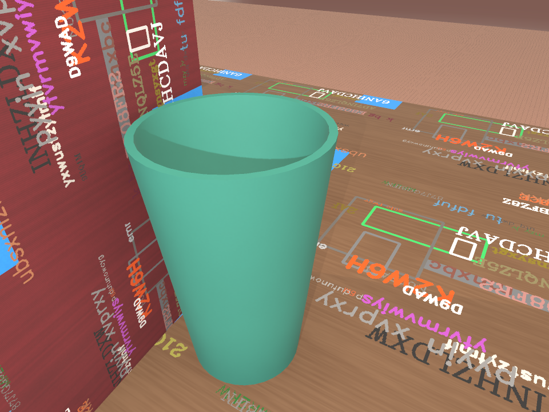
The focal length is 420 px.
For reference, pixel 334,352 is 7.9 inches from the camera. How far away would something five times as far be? 39.5 inches
